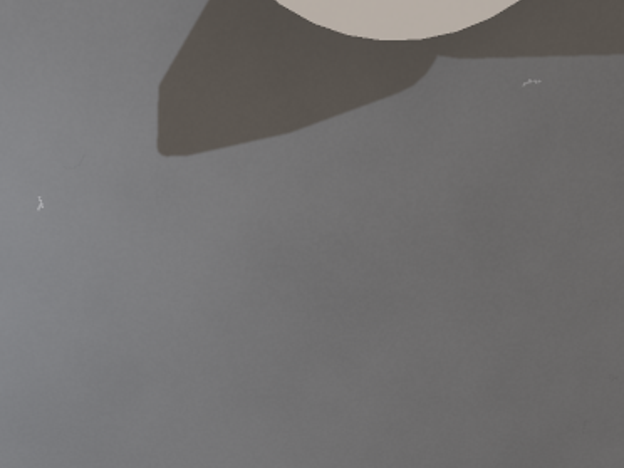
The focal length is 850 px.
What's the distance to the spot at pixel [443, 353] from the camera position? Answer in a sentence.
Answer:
In camera coordinates, the spot at pixel [443, 353] has a depth of 18 cm.
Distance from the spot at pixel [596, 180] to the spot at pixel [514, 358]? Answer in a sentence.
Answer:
The straight-line distance between the spot at pixel [514, 358] and the spot at pixel [596, 180] is 4.1 cm.
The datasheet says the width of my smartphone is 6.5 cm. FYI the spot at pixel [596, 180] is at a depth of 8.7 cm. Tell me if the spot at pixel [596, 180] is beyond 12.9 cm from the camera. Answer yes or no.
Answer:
No
